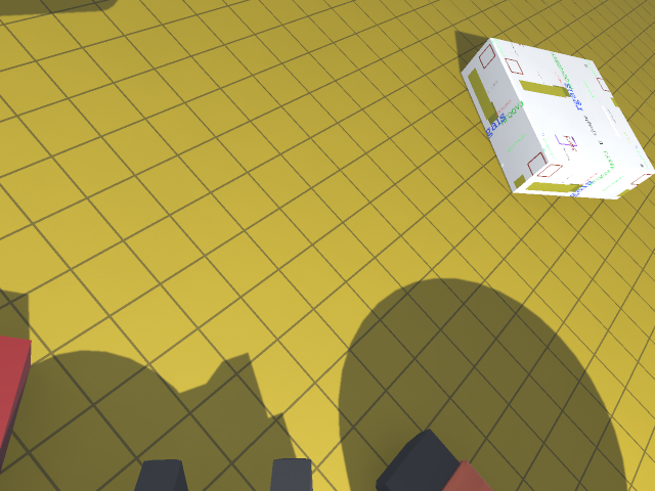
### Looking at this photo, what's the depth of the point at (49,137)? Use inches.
~7 inches.

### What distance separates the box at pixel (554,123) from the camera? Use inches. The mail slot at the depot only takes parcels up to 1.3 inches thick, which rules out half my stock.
~10 inches.

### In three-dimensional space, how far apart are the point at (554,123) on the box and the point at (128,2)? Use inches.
~7 inches.

